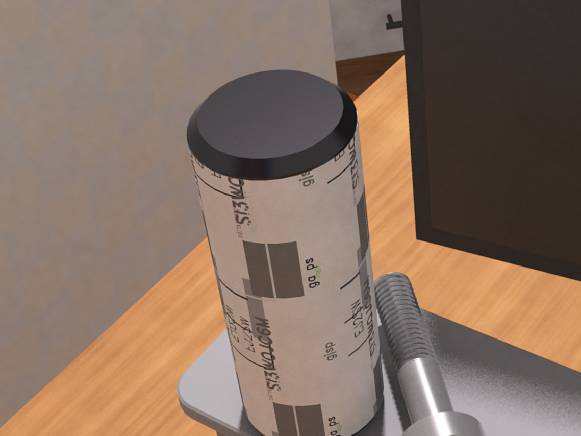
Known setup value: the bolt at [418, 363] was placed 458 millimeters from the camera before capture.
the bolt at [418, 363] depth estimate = 458 millimeters
